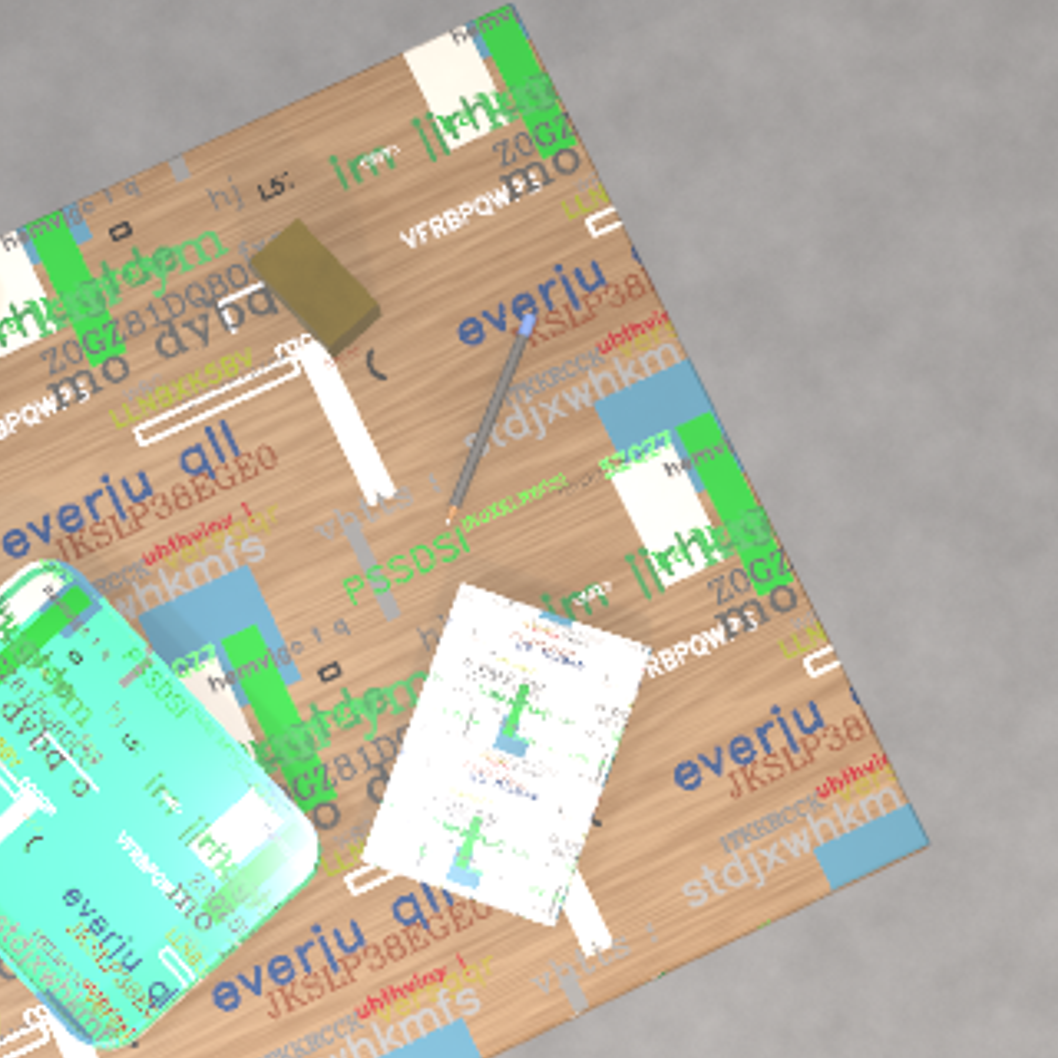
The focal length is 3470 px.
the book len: 0.17m
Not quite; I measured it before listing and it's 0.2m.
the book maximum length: 0.2m
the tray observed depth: 2.37m
